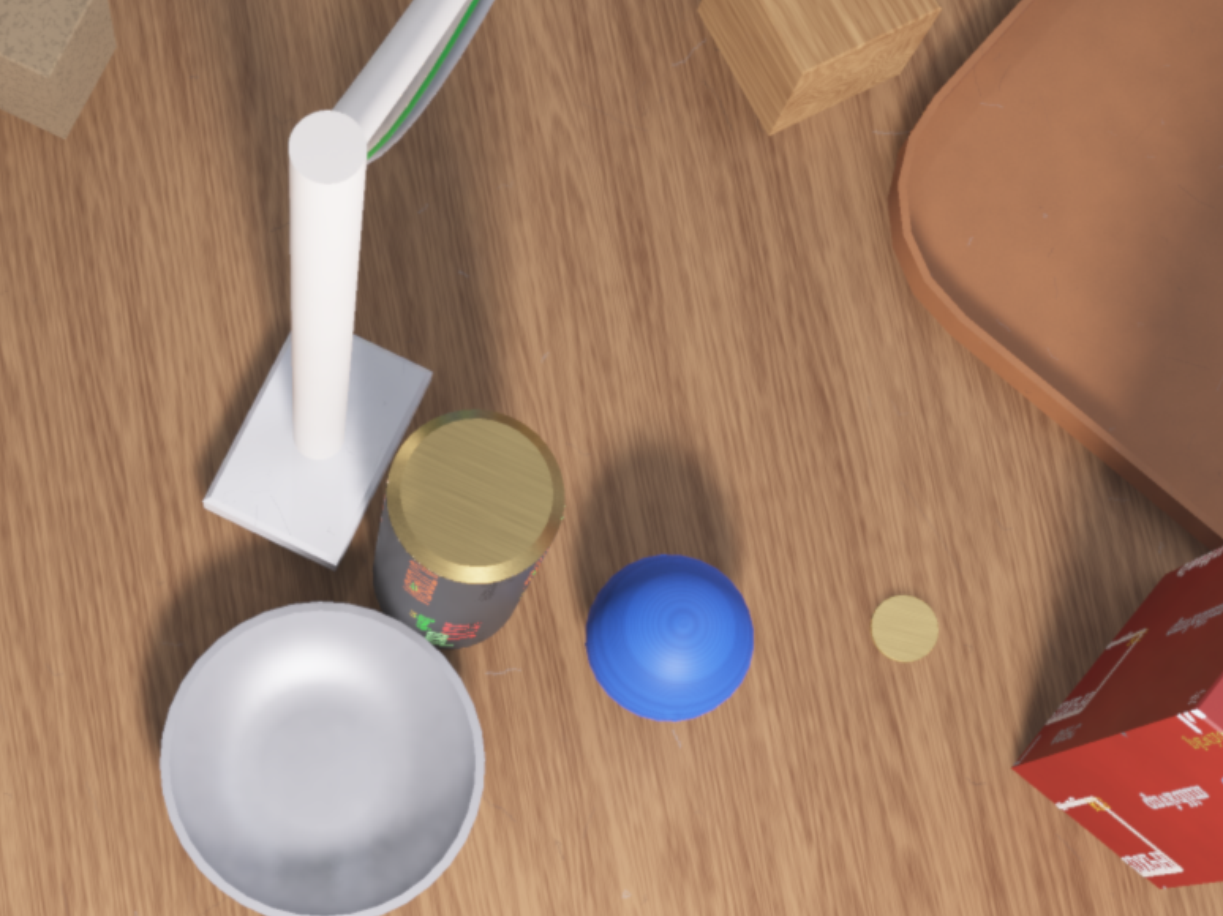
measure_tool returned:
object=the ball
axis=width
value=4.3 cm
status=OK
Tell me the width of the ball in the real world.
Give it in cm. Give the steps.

True size = 4.3 cm (given)
There's nothing to calculate: the width is 4.3 cm.
